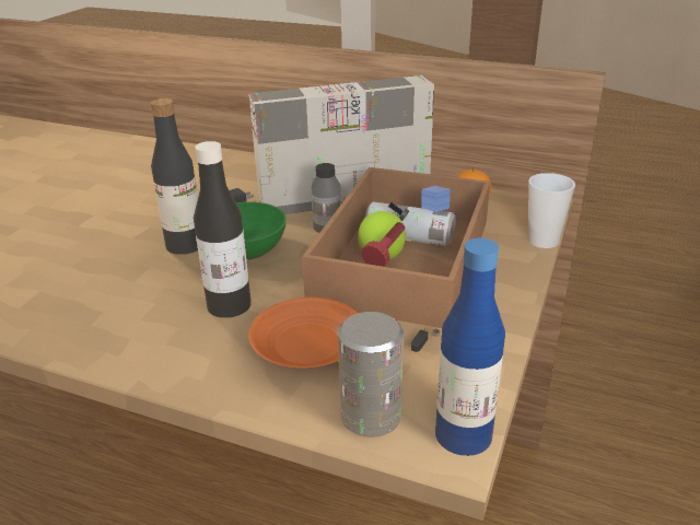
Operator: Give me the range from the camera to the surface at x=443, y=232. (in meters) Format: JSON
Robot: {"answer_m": 1.029}
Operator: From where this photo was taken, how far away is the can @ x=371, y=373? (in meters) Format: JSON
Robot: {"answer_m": 0.68}
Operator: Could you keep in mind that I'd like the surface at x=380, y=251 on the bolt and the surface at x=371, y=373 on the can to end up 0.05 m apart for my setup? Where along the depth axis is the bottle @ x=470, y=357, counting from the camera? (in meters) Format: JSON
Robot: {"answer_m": 0.64}
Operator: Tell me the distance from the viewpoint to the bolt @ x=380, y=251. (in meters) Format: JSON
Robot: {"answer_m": 0.917}
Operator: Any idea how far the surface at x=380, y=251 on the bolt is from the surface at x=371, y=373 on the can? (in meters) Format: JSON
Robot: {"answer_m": 0.269}
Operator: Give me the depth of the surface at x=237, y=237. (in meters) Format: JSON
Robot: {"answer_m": 0.87}
